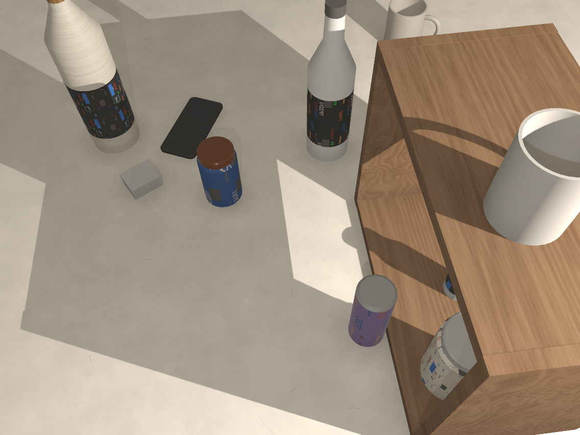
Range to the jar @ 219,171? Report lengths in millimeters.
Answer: 820 mm
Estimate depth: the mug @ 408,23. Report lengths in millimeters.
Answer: 1053 mm
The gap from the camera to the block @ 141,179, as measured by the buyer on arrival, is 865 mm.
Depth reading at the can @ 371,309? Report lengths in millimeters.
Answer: 625 mm
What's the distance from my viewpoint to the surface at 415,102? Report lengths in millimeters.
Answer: 550 mm
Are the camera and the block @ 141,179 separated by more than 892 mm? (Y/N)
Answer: N
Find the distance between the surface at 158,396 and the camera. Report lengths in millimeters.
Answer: 696 mm
